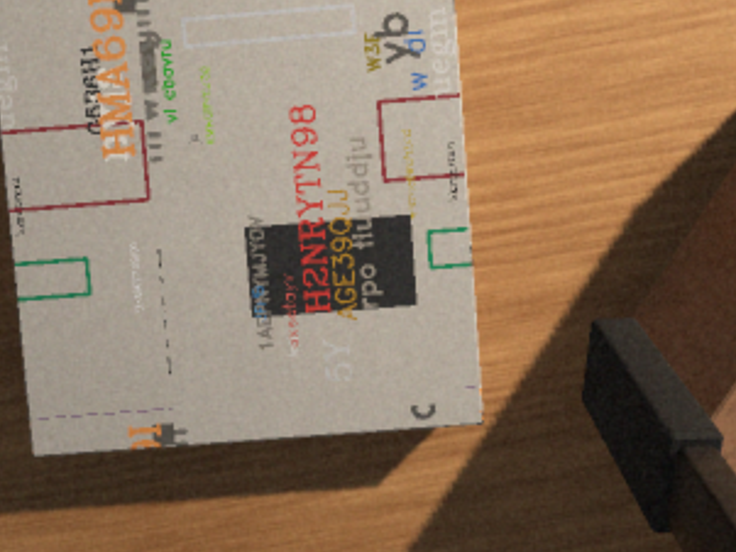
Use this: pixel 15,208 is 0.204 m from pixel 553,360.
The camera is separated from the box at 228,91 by 0.292 m.
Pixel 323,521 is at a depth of 0.348 m.
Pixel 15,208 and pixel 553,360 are 0.204 m apart.
